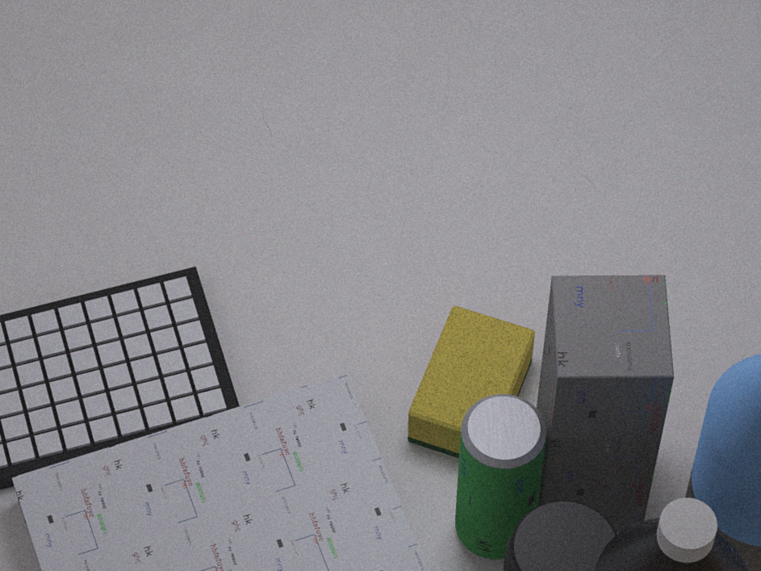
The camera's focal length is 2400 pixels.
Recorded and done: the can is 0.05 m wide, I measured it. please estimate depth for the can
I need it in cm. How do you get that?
Real size = 5.0 cm (from the question)
Edges: (458, 473), (540, 480)
Size in the image = sqrt((540 - 458)^2 + (480 - 473)^2) = 82 px
Depth = focal length * real size / size in the image = 2400 * 5.0 / 82 = 146.3 cm
